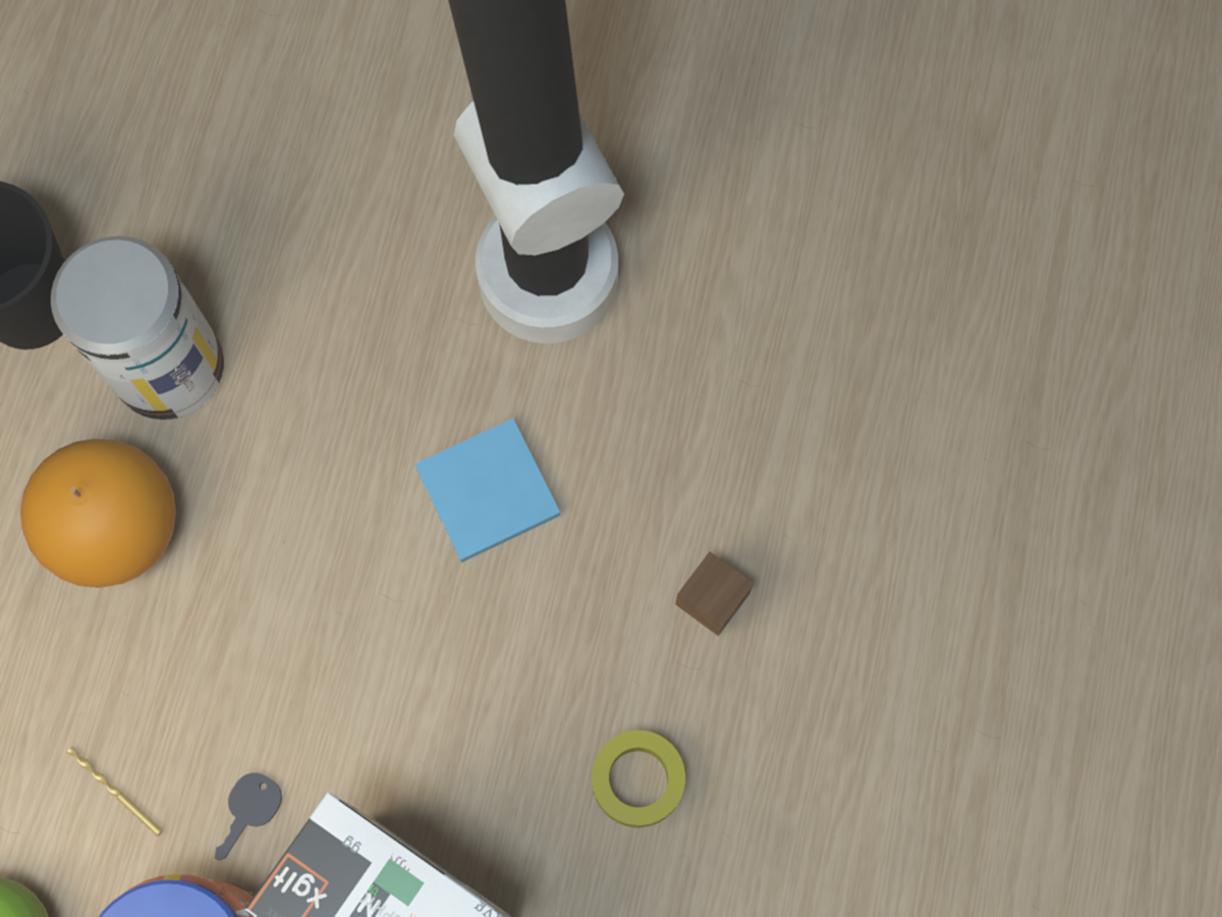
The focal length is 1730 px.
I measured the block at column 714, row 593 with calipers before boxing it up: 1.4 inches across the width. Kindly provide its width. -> I'll go with the given 1.4 inches.
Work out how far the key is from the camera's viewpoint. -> It's 41.6 inches away.
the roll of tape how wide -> 2.2 inches wide.
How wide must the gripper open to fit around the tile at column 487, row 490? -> 2.7 inches
